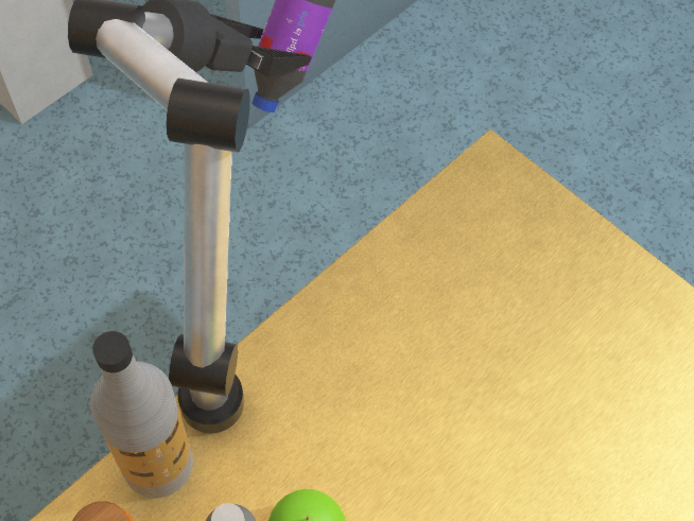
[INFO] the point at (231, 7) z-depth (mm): 1765
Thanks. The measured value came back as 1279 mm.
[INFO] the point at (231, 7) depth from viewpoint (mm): 1279
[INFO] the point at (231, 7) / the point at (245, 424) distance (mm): 648
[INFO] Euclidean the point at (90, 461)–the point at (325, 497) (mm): 582
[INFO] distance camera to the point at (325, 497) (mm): 741
